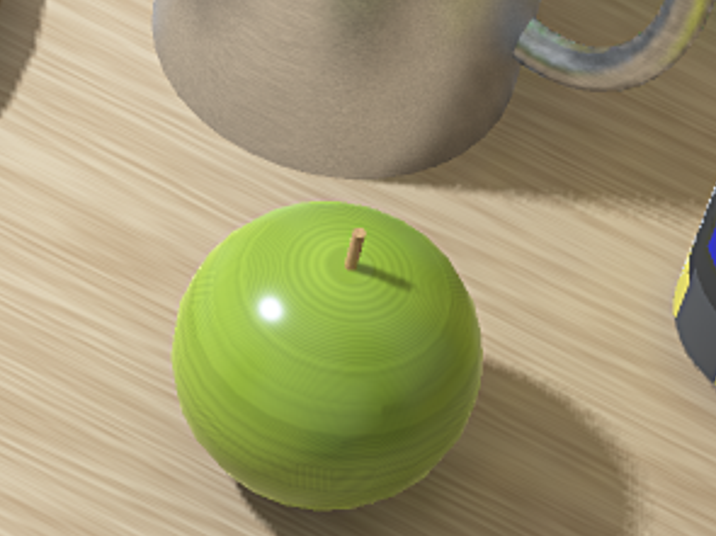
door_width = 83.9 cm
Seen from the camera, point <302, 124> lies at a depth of 70.1 cm.
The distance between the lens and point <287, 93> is 69.5 cm.
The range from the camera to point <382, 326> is 61.7 cm.
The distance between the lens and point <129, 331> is 67.6 cm.
